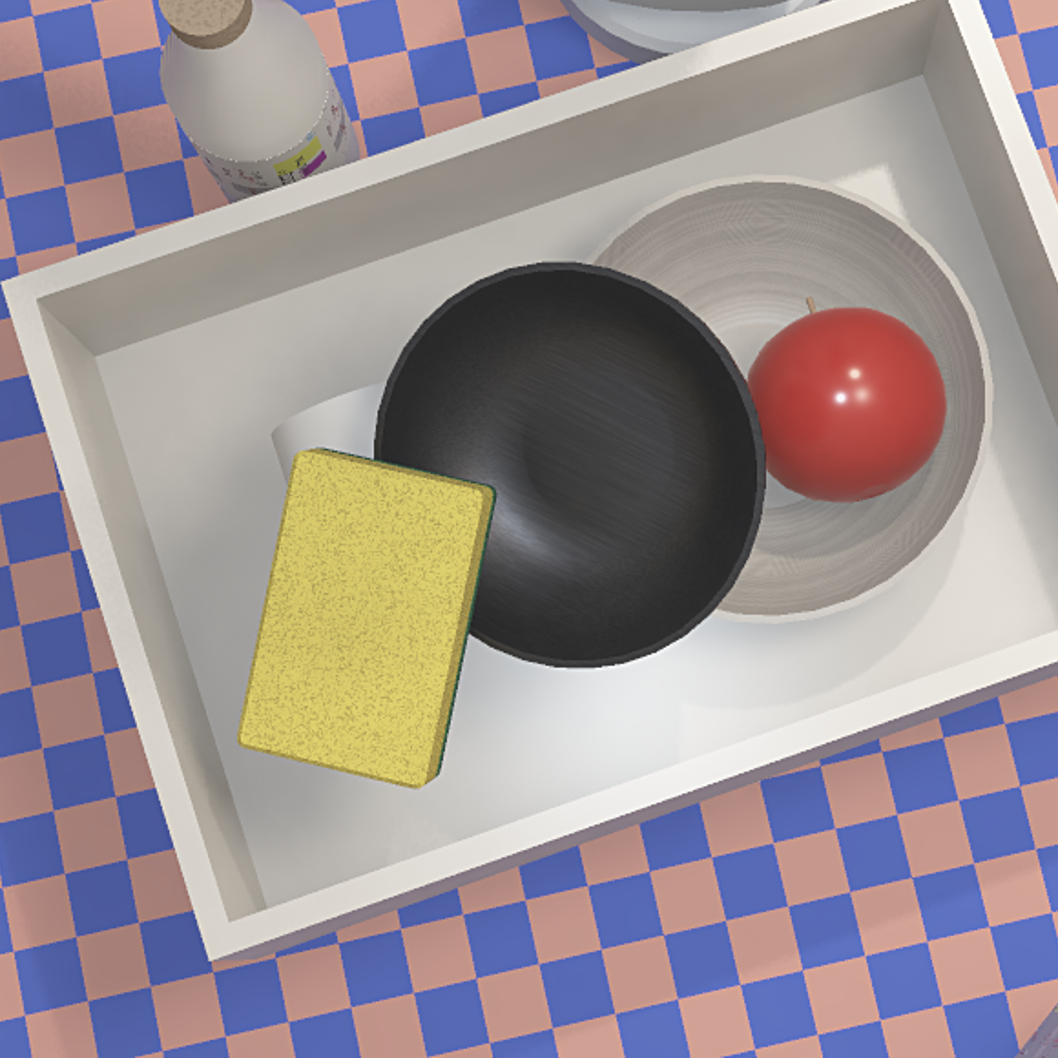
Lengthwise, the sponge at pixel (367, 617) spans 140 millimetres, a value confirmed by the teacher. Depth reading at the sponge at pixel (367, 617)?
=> Approximately 1400 millimetres.
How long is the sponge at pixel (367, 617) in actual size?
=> 140 millimetres.
